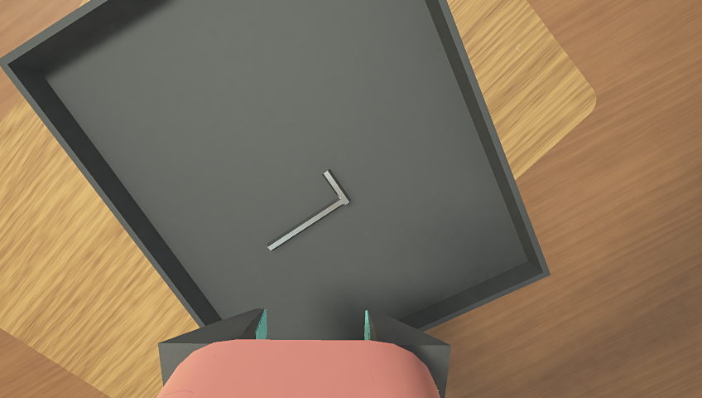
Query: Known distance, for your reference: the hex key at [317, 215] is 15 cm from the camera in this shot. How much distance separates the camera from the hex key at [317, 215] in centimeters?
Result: 15 cm.
